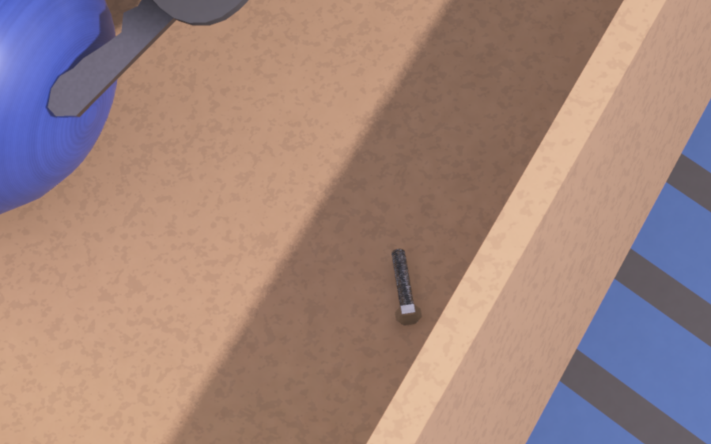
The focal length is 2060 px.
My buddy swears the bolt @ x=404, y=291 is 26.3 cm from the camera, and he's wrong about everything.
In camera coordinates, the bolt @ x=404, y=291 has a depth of 42.7 cm.
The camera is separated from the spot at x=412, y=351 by 42.3 cm.
